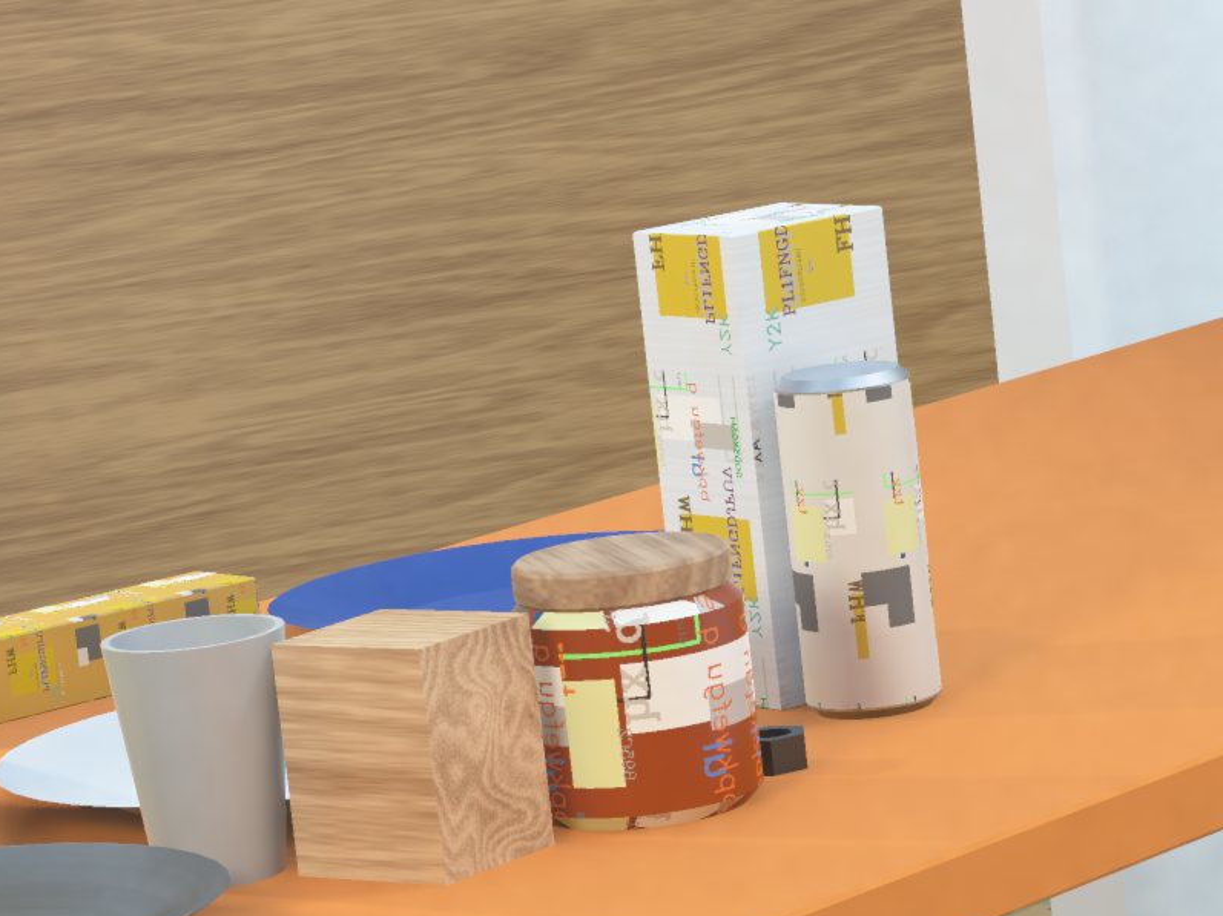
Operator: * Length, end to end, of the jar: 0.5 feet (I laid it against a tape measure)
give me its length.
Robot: 0.5 feet.
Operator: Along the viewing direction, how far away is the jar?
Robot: 9.9 feet.
